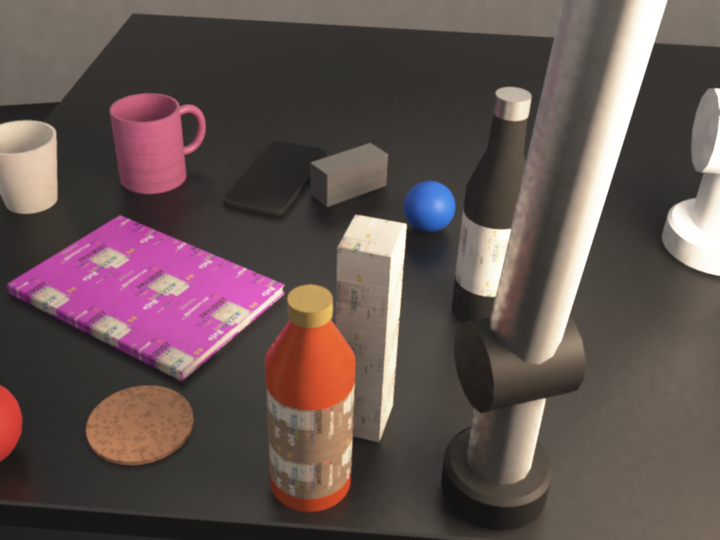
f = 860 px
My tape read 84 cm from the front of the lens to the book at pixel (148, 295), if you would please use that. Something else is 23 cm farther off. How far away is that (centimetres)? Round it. 107
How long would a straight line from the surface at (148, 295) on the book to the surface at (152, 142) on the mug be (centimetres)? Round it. 22
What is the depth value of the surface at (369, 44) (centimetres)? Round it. 141
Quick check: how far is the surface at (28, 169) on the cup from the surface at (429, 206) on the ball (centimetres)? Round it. 43
